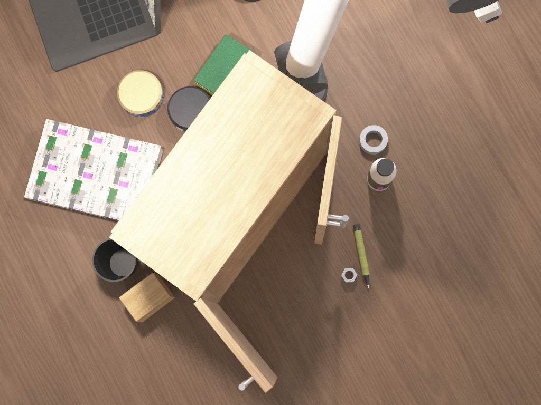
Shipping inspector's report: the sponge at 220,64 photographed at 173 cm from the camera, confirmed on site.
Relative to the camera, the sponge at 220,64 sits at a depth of 173 cm.
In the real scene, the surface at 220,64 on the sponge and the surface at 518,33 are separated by 58 cm, point to point.
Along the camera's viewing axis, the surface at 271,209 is 171 cm out.
